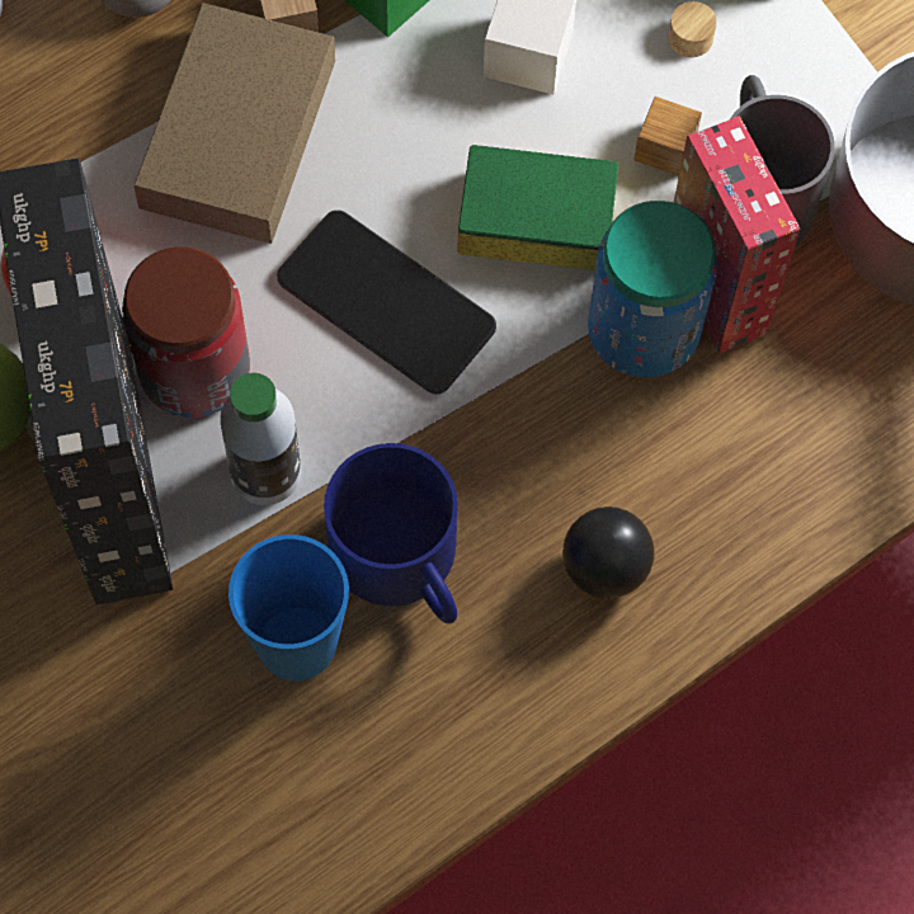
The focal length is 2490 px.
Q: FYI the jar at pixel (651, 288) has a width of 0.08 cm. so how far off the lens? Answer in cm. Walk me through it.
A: 0.08 cm can't be right, so I'll go by the picture.
Real size ≈ 7.9 cm
Edges: (595, 280), (709, 297)
Size in pixels = √((709 - 595)² + (297 - 280)²) = 115 px
Depth = focal length × real size / size in pixels = 2490 × 7.9 / 115 = 171.1 cm
